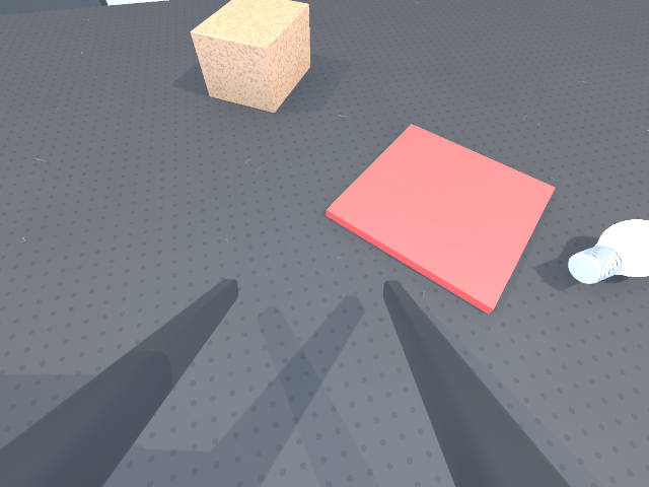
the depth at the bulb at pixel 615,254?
Roughly 16.6 cm.
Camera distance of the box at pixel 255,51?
Roughly 22.8 cm.
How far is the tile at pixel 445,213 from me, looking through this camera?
Roughly 20.2 cm.
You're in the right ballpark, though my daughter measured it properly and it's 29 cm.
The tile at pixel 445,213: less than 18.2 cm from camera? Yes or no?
No.
